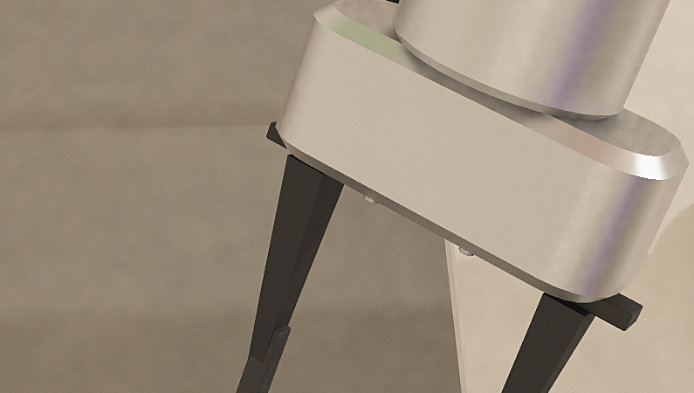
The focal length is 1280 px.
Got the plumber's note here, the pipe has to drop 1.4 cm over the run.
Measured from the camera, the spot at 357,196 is 179.5 cm away.
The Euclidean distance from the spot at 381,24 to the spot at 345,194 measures 141.1 cm.
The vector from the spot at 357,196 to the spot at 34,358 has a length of 48.9 cm.
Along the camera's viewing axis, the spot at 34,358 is 163 cm out.
